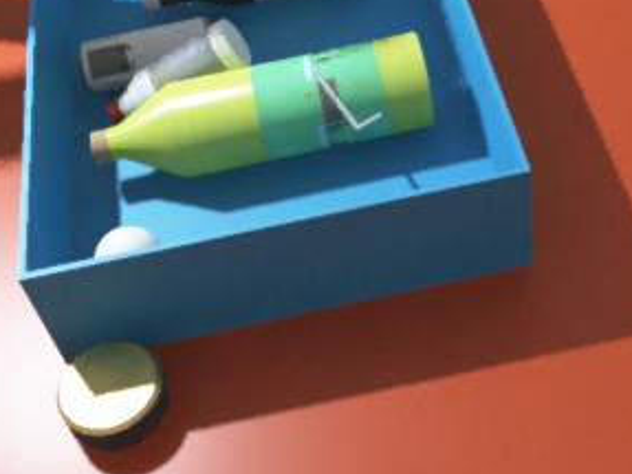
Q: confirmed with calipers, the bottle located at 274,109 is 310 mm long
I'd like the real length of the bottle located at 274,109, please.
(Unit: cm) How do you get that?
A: Physical size: about 31.0 cm (from the question)
No estimate is needed, so the answer is 31.0 cm.
